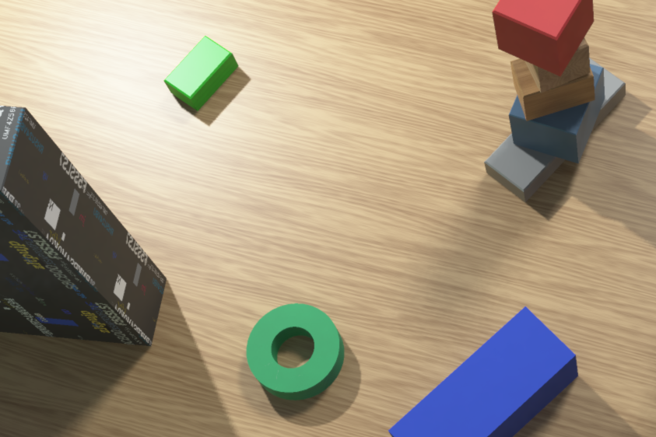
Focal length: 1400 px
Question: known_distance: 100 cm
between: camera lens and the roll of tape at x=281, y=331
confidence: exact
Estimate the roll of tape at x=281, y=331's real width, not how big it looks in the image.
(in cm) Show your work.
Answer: Depth ≈ 100.0 cm (your figure)
Edge pixels: (256, 377), (334, 325)
Span in the image = √((334 − 256)² + (377 − 325)²) = 94 px
True span = depth × span in the image / focal length = 100.0 × 94 / 1400 = 6.7 cm
